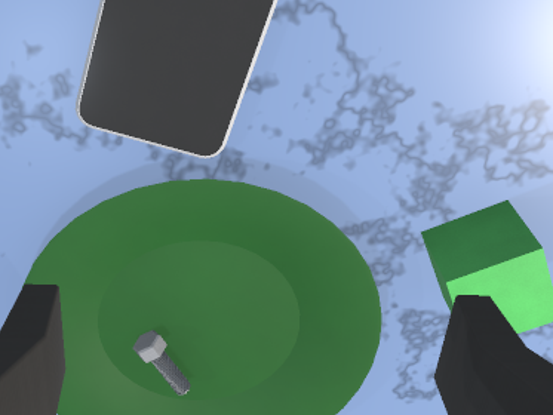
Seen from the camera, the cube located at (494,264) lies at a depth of 38 cm.
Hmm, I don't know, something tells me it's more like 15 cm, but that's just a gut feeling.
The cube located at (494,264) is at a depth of 38 cm.
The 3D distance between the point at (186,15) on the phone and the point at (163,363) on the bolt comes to 19 cm.
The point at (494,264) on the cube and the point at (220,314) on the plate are 15 cm apart.
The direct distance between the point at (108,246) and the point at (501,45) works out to 21 cm.
